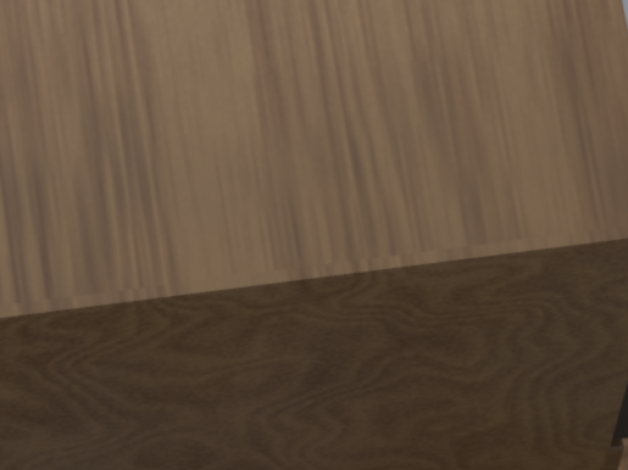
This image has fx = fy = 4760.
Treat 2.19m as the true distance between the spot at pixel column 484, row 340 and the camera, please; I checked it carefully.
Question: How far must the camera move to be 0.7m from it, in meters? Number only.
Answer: 1.49

